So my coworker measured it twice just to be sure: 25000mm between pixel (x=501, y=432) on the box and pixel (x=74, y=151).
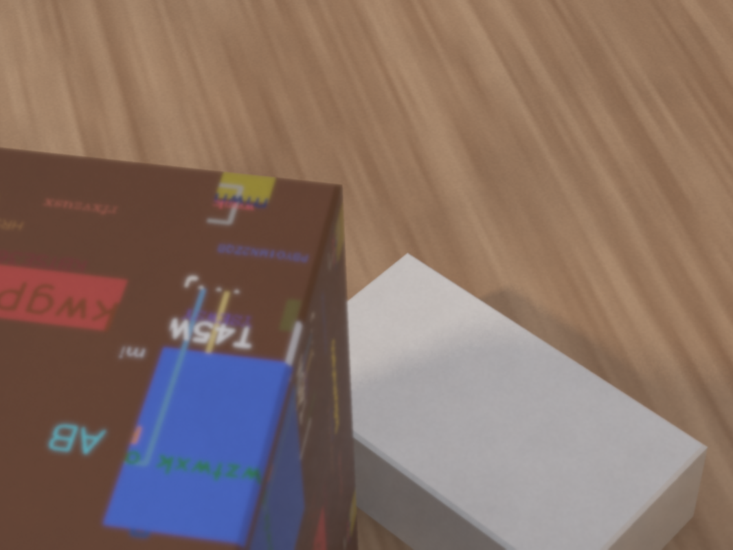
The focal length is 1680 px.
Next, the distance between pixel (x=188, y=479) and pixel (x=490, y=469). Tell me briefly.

129mm or so.

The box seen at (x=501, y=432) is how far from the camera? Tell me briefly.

The box seen at (x=501, y=432) sits about 327mm away.

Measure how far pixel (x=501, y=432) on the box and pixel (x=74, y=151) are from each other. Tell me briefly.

It looks closer to 150mm, so I'd double-check that 25000mm.

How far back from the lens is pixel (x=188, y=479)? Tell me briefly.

About 201mm from the camera.

